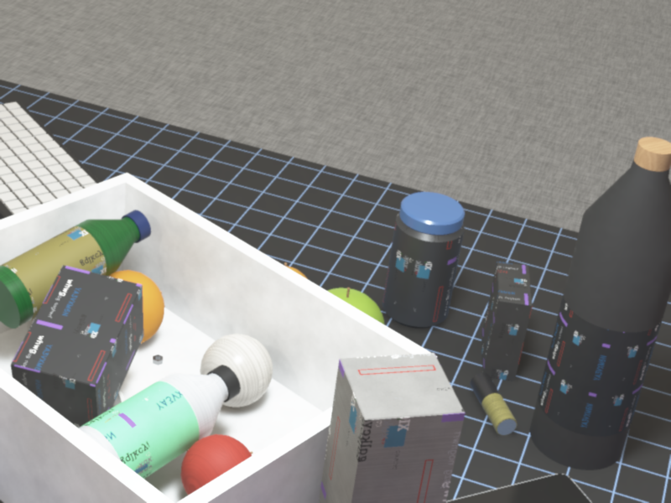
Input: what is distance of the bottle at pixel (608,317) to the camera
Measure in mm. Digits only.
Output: 1090
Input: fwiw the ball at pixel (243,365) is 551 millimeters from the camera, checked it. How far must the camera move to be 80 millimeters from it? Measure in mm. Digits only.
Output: 471
